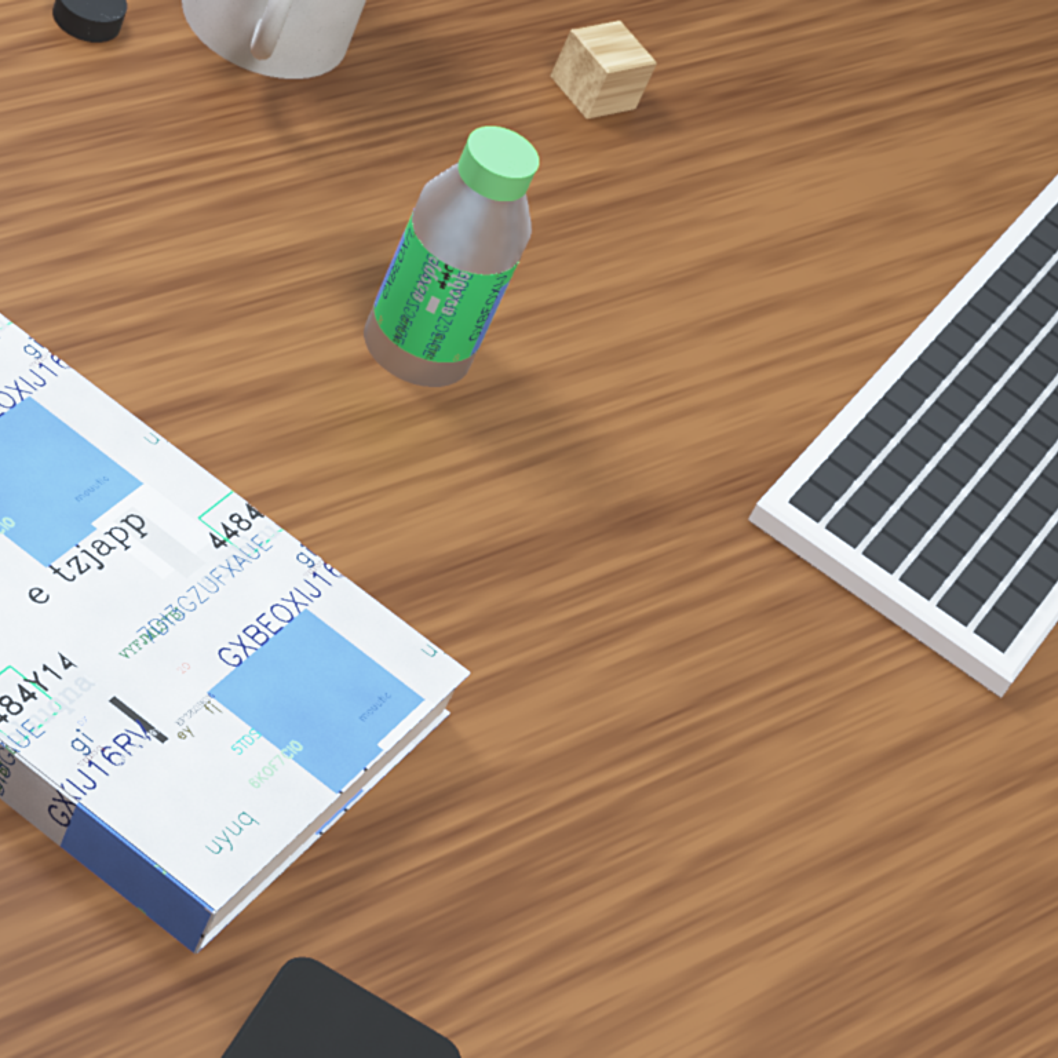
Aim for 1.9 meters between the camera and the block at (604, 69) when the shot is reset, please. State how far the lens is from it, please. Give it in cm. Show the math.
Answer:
Real size ≈ 4.2 cm
Opposite edges: (569, 98), (637, 40)
Apparent size = √((637 − 569)² + (98 − 40)²) = 89 px
Focal length ≈ 3180 px
Depth = focal length × real size / apparent size = 3180 × 4.2 / 89 = 150.1 cm
